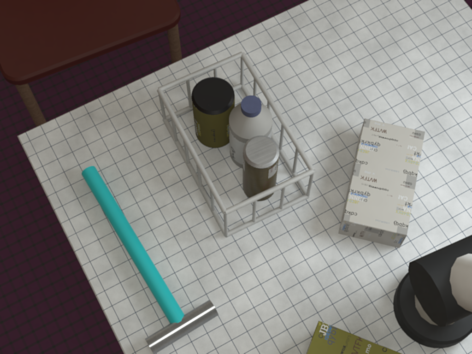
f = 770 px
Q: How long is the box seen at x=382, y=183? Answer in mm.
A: around 188 mm
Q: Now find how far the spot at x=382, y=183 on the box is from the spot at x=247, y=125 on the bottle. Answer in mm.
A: around 227 mm
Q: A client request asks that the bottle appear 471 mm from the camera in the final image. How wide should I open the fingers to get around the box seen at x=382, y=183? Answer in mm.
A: around 99 mm
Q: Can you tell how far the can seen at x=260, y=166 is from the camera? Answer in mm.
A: around 1106 mm
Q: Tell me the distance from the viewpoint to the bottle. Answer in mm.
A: around 1137 mm
